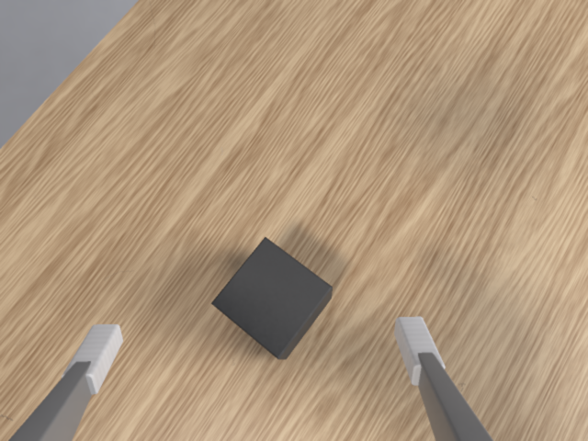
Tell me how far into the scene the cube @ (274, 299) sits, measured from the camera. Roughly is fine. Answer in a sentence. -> I'd say 20 centimeters.
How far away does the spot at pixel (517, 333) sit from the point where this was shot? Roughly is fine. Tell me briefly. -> 23 centimeters from the camera.
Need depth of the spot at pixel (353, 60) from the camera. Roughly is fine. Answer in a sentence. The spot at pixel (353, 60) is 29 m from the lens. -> 29 m can't be right. It looks like about 29 centimeters.
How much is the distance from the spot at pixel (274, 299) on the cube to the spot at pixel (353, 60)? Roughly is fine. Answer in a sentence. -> They're about 18 centimeters apart.
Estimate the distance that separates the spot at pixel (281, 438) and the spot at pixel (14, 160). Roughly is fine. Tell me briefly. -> Looks like 24 centimeters.
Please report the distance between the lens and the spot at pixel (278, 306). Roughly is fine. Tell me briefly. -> Looks like 20 centimeters.
